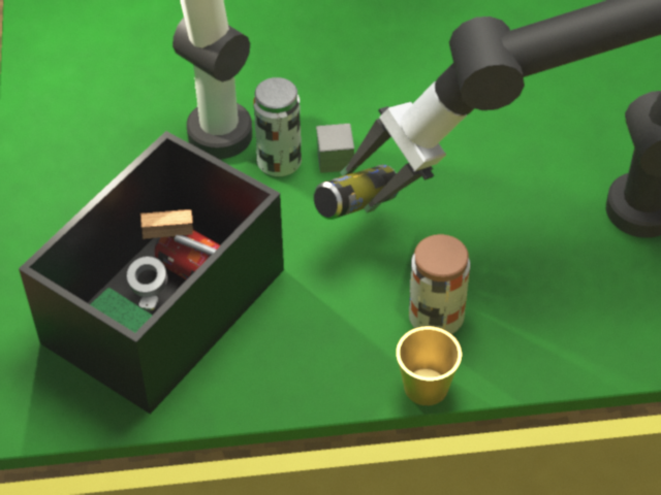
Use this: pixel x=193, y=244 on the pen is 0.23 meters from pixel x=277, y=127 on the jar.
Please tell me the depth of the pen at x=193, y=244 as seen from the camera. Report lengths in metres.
2.01
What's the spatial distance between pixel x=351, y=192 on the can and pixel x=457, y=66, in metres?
0.26
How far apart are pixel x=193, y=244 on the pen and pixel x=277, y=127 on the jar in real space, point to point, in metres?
0.23
